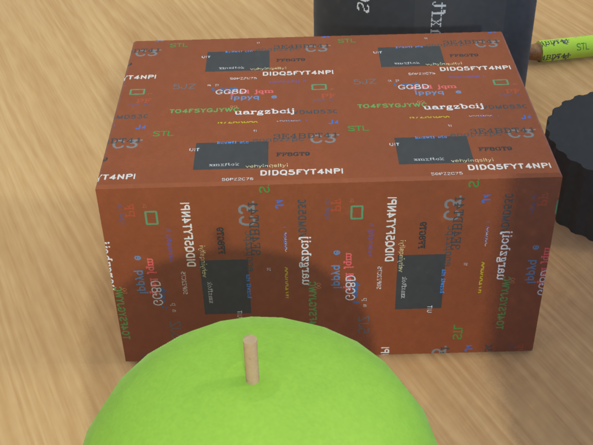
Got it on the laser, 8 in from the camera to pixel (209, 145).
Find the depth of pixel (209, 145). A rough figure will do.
The camera is 8 in from pixel (209, 145).

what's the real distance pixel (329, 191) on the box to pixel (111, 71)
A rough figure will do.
I get 6 in.

